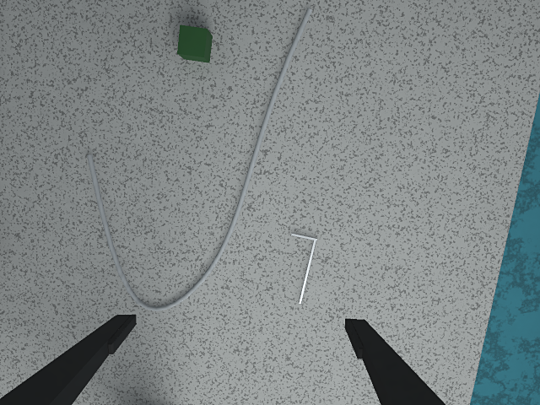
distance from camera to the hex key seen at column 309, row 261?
The hex key seen at column 309, row 261 sits about 432 mm away.
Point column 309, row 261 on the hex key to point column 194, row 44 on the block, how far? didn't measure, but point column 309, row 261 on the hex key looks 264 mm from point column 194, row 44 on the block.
I get 260 mm.
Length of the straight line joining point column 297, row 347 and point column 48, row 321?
Just about 303 mm.
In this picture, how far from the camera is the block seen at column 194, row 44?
Roughly 377 mm from the viewpoint.
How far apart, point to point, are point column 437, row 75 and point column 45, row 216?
About 461 mm.
